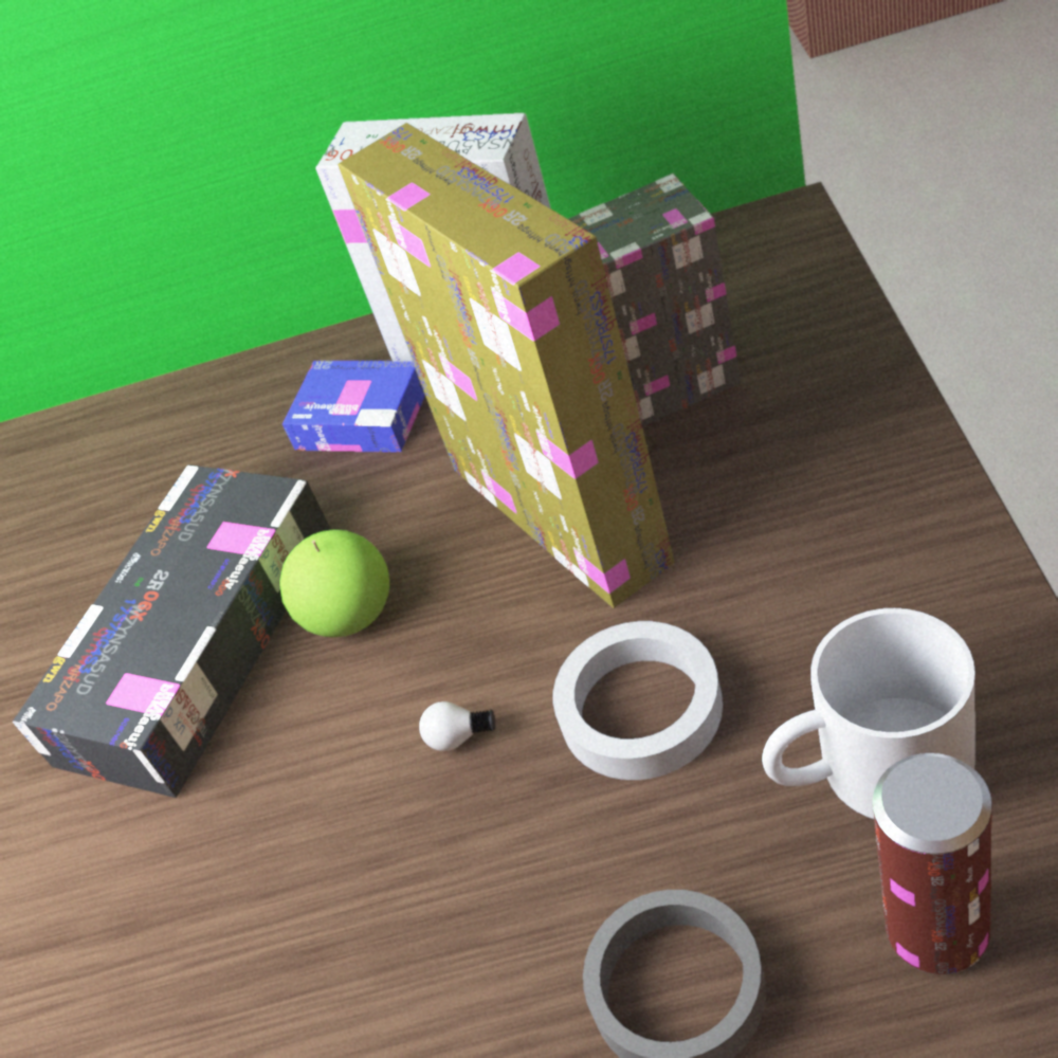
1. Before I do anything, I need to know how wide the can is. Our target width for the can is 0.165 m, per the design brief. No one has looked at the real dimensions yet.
Measured across, the can comes to 0.051 m.
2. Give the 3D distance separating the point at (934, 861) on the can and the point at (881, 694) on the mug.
Going straight from the point at (934, 861) on the can to the point at (881, 694) on the mug covers 0.207 m.
